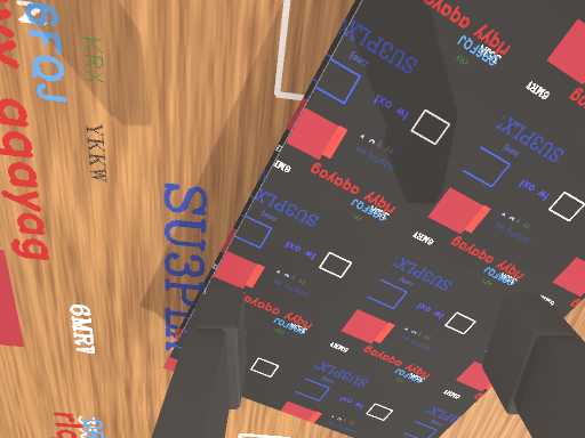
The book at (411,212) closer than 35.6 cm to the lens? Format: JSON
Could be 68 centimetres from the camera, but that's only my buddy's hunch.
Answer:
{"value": true}
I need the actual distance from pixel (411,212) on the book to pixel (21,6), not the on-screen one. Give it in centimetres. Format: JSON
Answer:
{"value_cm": 13}
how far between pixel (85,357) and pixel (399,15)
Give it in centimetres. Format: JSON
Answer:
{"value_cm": 17.7}
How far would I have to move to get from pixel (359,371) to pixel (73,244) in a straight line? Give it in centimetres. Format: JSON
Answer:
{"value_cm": 11.8}
